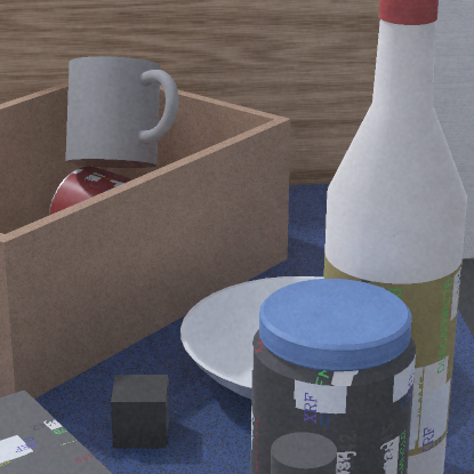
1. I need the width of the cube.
35 mm
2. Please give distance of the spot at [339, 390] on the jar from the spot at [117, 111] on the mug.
424 mm
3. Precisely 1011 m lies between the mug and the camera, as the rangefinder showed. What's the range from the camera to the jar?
653 mm
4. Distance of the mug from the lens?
Roughly 1011 mm. The 1011 m figure must have the wrong number or unit.
